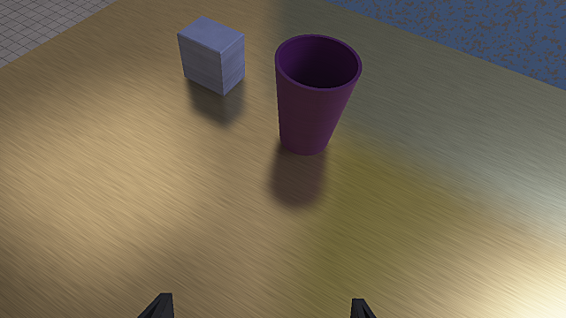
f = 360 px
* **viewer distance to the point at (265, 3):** 49.7 cm
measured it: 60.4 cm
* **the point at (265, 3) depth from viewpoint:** 60.4 cm
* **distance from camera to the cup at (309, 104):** 34.2 cm
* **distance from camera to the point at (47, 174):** 38.1 cm
